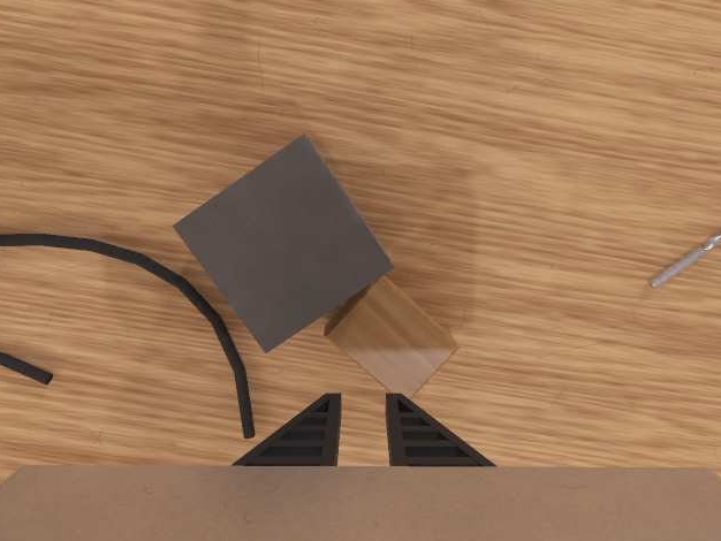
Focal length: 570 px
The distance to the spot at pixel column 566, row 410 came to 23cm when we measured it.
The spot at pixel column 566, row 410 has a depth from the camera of 23cm.
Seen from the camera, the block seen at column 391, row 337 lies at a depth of 21cm.
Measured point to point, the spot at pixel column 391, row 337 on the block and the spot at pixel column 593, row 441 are 10cm apart.
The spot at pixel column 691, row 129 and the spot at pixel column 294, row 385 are 18cm apart.
